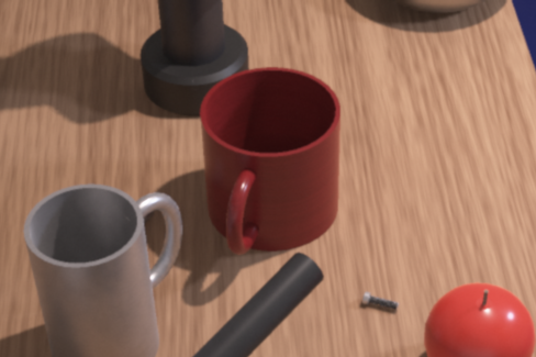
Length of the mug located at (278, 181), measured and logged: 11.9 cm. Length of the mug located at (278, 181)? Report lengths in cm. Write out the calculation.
Real size = 11.9 cm, as given
Answer: 11.9 cm
